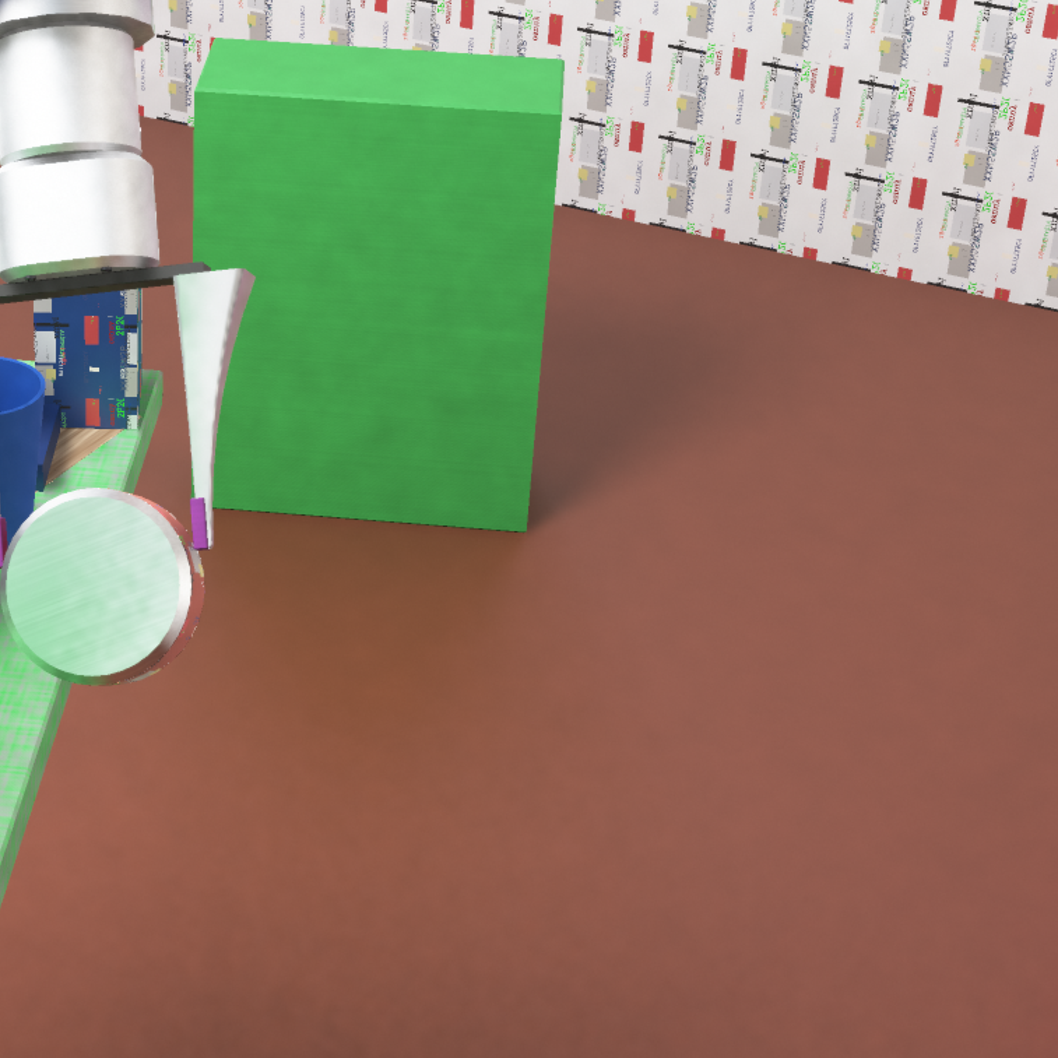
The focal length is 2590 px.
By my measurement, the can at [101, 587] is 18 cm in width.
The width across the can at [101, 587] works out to 18 cm.
